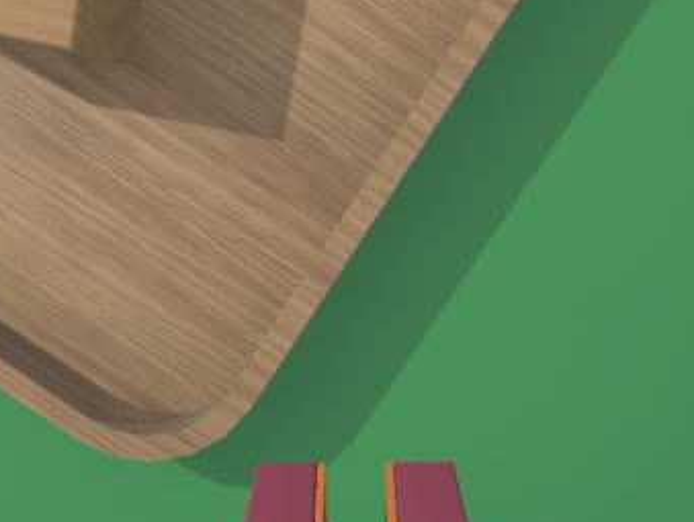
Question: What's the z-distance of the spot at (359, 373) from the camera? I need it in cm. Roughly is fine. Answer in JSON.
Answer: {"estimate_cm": 27}

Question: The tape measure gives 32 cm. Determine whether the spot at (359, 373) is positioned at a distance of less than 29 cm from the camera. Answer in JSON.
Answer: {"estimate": false}

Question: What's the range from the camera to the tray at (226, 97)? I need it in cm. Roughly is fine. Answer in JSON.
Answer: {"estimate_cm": 31}

